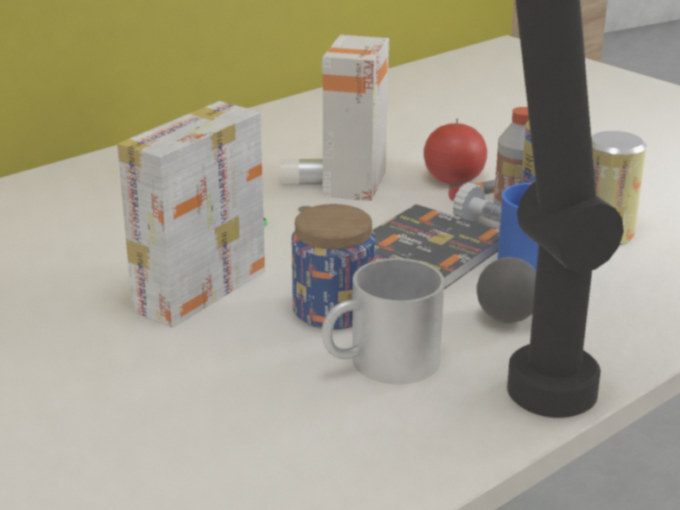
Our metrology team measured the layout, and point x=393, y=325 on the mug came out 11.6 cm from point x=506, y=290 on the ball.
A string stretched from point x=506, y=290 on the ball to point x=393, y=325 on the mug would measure 11.6 cm.
